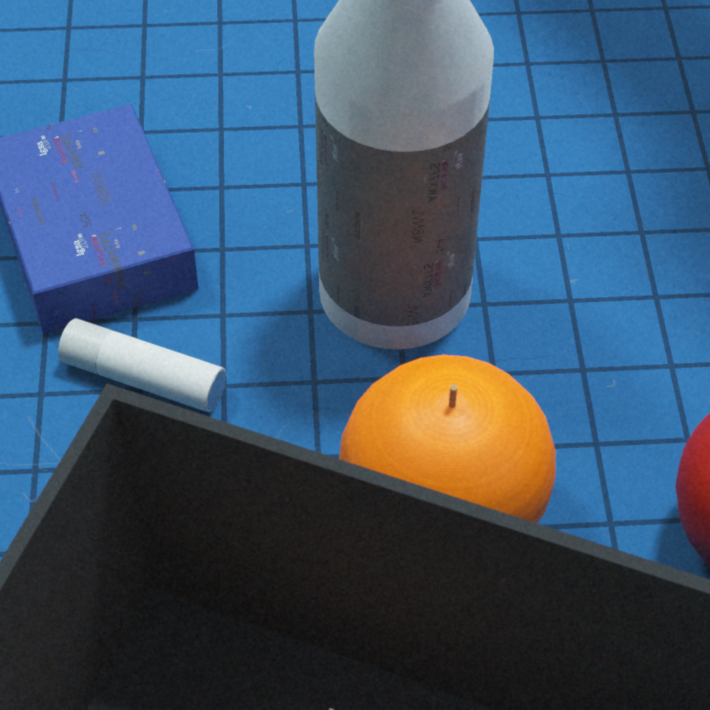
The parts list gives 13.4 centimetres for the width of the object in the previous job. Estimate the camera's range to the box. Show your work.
Actual span ≈ 6.7 cm
Edge pixels: (10, 238), (169, 192)
Span in pixels = √((169 − 10)² + (238 − 192)²) = 166 px
Focal length ≈ 1610 px
Distance from the camera = focal length × actual span / span in pixels = 1610 × 6.7 / 166 = 65.0 cm
